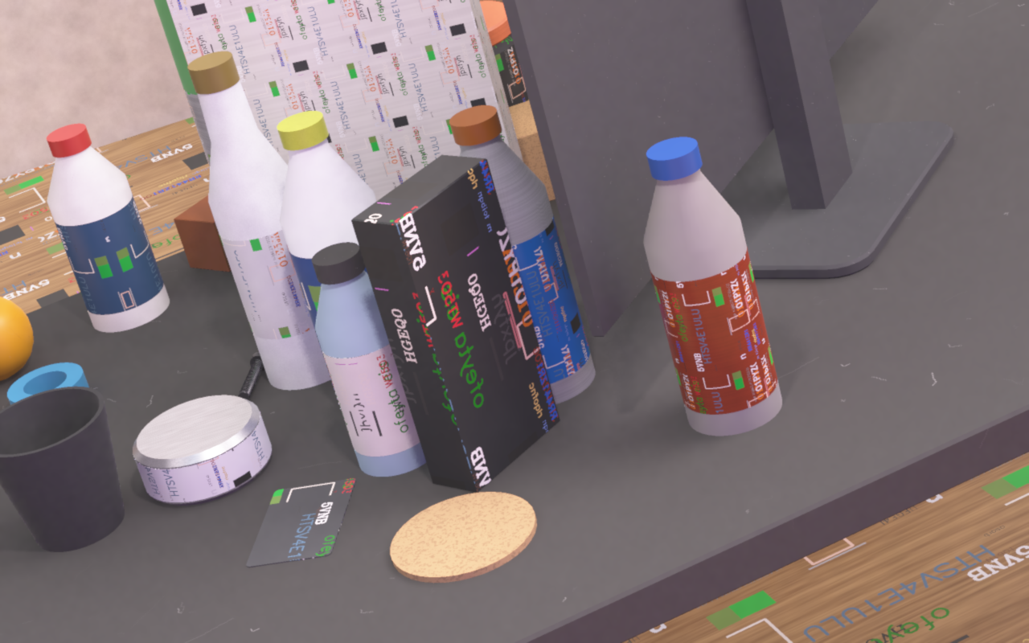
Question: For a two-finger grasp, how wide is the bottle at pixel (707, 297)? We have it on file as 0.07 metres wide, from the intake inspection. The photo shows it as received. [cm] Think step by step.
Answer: Real size = 7.0 cm, as given
No estimate is needed, so the answer is 7.0 cm.
